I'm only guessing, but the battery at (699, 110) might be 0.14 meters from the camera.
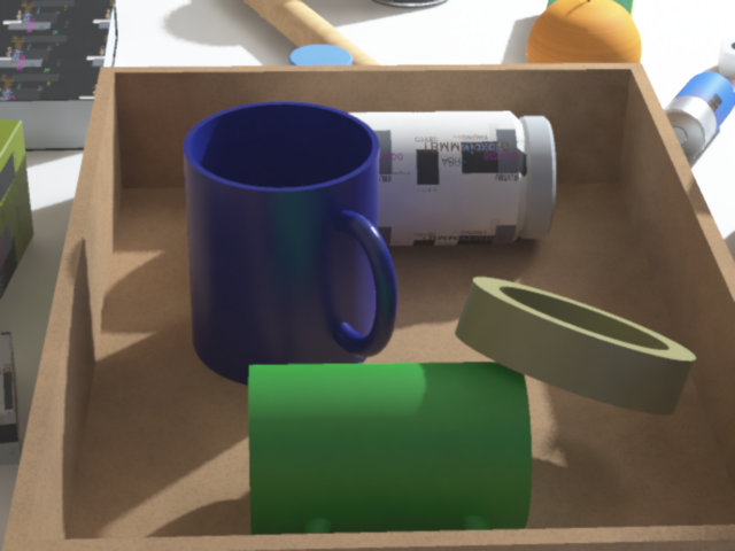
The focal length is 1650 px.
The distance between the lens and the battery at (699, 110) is 0.97 meters.
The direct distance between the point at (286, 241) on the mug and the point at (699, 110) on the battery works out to 0.34 meters.
